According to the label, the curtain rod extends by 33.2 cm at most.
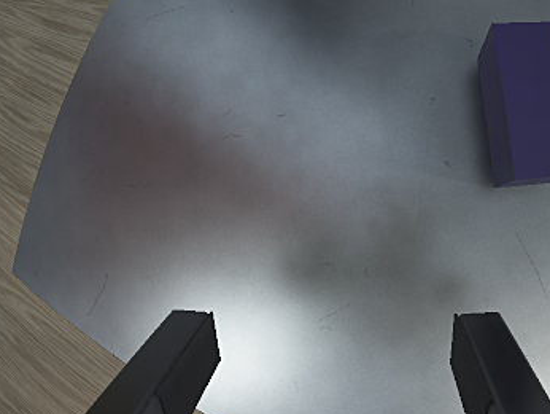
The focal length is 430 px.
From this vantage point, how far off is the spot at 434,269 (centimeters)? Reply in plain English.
The distance from the camera to the spot at 434,269 is 14.7 centimetres.

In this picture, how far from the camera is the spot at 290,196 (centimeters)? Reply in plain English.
The range from the camera to the spot at 290,196 is 16.4 centimetres.

